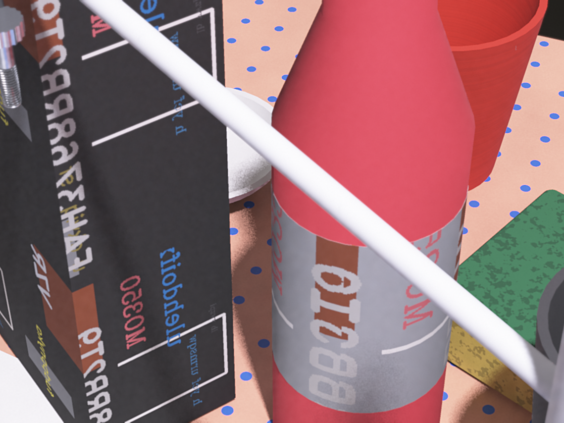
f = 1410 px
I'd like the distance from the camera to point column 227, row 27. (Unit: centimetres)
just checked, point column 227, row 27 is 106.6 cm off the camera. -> 106.6 cm
